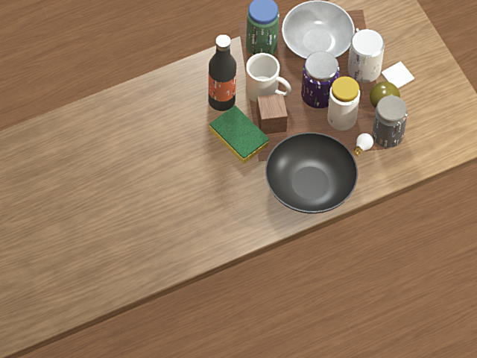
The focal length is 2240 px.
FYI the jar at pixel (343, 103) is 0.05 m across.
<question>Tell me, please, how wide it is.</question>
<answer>0.05 m</answer>
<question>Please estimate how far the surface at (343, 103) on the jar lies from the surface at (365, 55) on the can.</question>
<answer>0.11 m</answer>
